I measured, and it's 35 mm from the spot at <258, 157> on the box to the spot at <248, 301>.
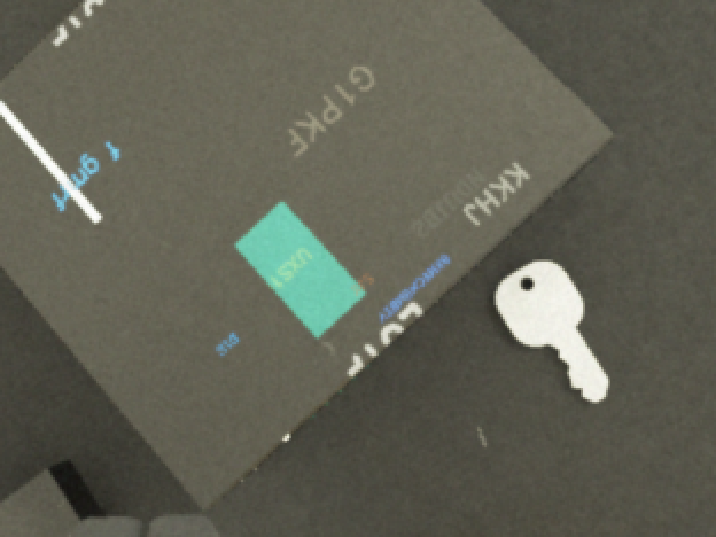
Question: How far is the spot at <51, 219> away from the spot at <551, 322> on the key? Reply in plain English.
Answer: It comes to 147 mm.

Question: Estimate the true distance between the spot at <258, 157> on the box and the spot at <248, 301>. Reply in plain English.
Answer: That's given as 35 mm.

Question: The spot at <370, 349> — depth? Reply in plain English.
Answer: 256 mm from the camera.

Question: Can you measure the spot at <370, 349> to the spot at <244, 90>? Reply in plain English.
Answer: Straight line: 70 mm.

